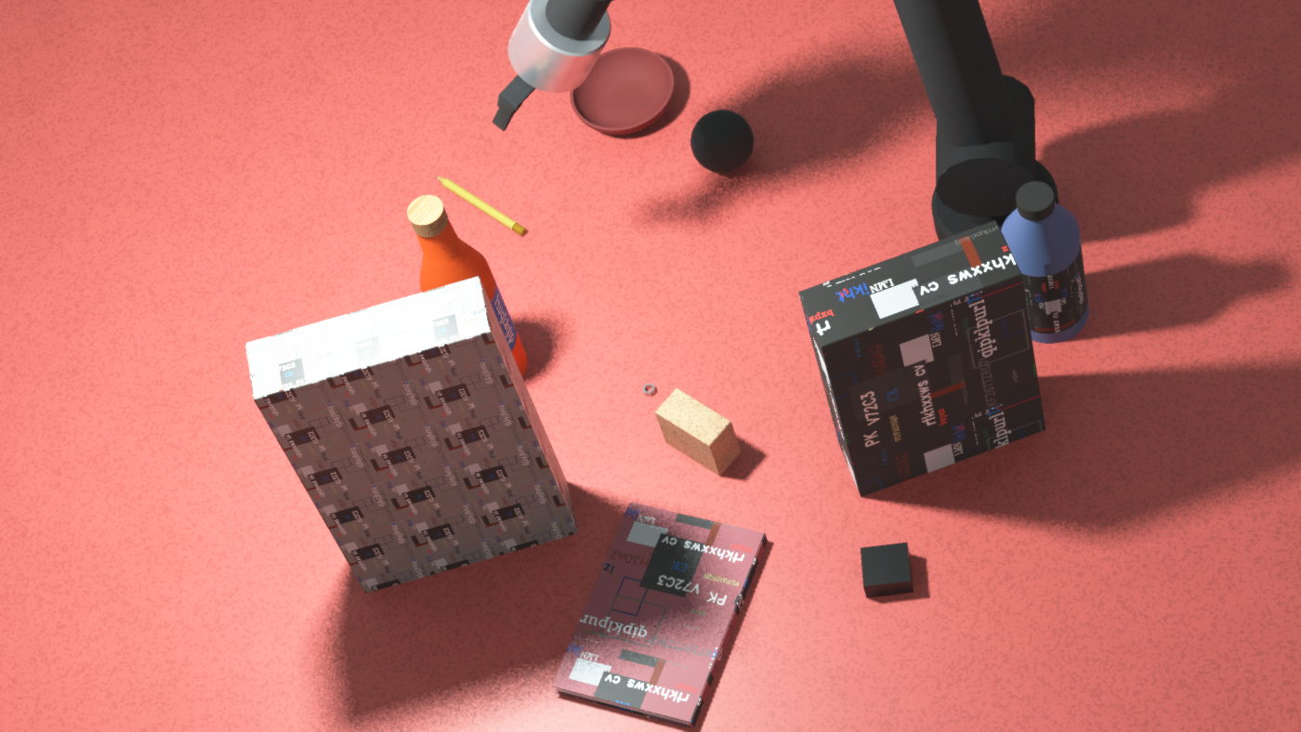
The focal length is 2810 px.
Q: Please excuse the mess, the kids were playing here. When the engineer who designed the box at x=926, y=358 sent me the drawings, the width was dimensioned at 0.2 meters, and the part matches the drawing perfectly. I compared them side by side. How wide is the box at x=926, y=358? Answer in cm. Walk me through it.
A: Physical span ≈ 20.0 cm (your figure)
Answer: 20.0 cm
